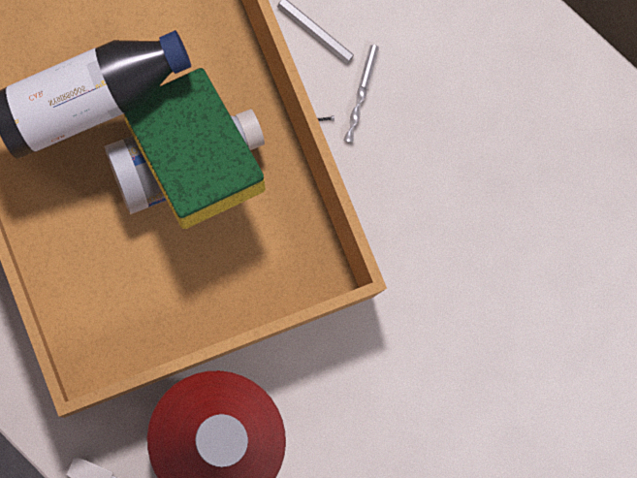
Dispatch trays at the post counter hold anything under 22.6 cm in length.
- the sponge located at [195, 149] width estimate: 7.2 cm
